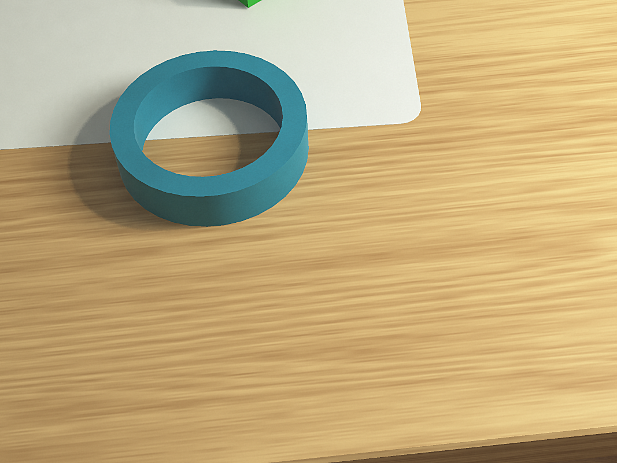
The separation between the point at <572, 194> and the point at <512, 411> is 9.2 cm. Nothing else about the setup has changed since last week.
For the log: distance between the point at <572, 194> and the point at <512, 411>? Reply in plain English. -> I'll go with the given 9.2 cm.
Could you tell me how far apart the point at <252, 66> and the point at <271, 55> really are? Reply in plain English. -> It comes to 3.1 cm.
